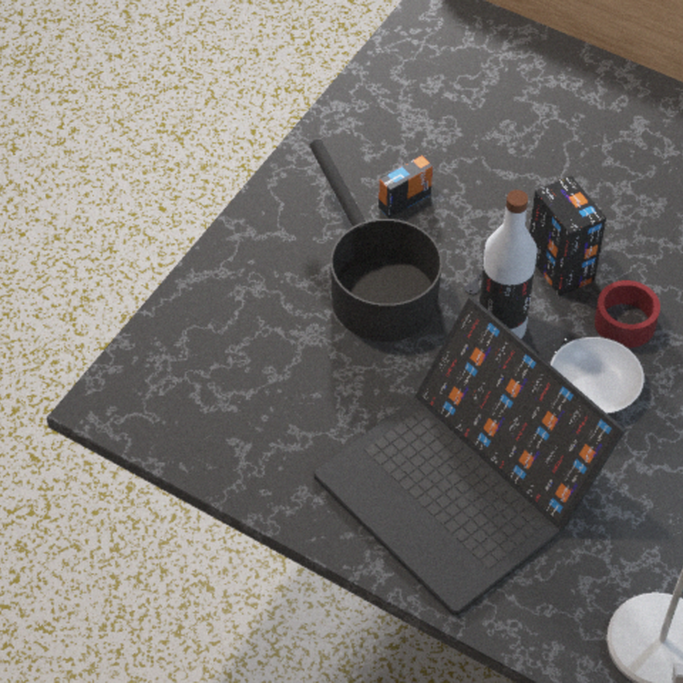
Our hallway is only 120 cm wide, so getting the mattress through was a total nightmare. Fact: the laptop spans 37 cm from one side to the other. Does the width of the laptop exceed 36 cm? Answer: yes
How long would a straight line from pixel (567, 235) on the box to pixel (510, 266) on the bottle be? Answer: 15 cm
